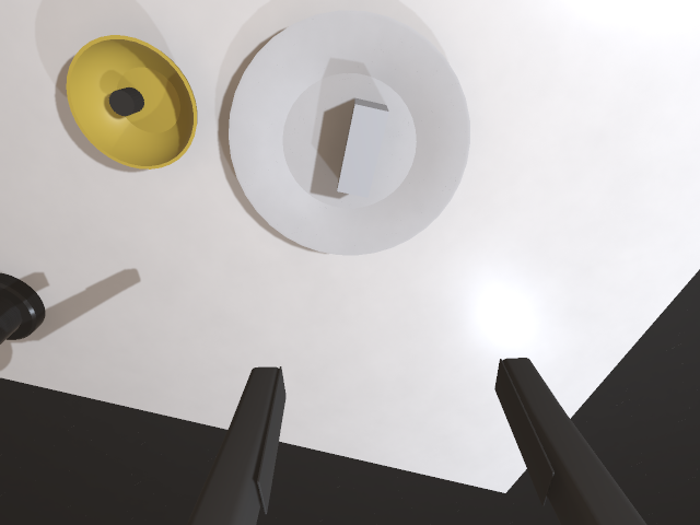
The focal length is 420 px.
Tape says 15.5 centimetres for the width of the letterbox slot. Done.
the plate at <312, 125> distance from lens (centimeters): 41.5
